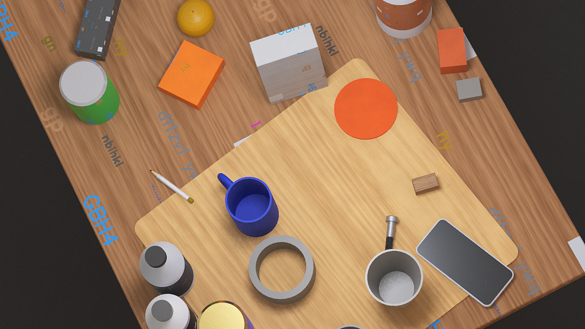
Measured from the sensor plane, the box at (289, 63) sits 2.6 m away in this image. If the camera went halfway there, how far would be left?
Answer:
1.3 m.
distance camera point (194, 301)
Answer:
2.69 m.
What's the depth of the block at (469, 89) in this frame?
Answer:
2.72 m.
